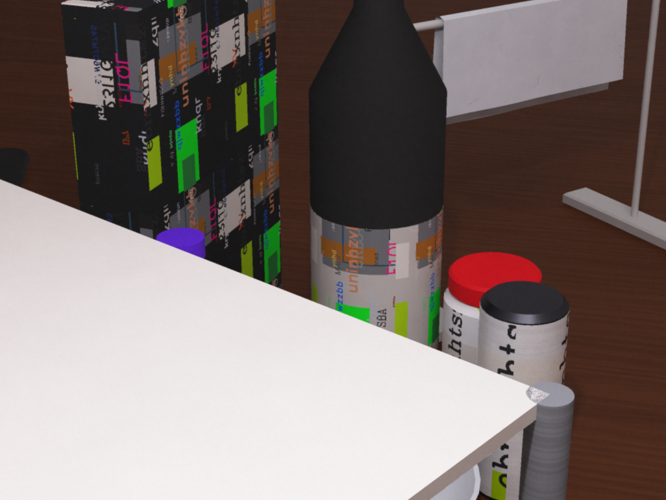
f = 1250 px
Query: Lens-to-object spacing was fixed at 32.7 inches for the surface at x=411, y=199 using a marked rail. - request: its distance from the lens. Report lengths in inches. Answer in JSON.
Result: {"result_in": 32.7}
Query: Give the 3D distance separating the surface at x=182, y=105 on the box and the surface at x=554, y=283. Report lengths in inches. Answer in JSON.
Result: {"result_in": 16.1}
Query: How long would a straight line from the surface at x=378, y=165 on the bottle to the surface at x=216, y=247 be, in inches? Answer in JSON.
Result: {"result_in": 8.5}
